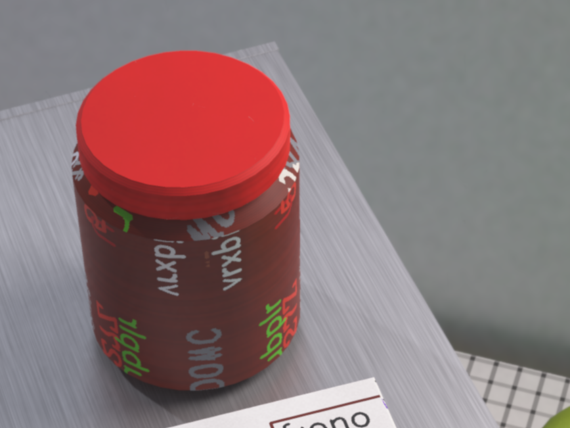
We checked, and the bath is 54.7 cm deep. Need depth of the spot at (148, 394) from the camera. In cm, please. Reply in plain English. It's roughly 65.3 cm from the lens.
